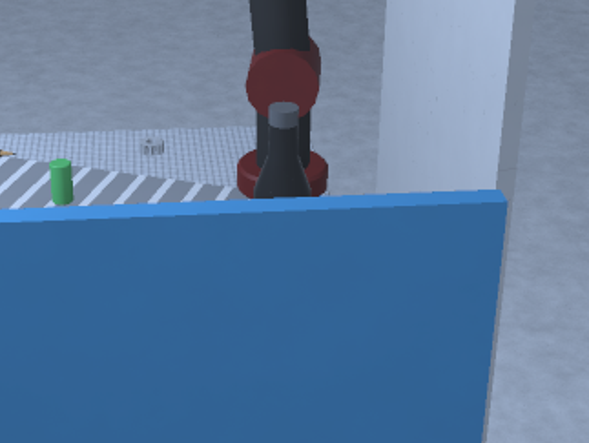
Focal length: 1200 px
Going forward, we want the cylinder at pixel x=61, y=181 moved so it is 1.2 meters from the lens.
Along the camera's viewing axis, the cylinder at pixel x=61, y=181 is 1.499 meters out.
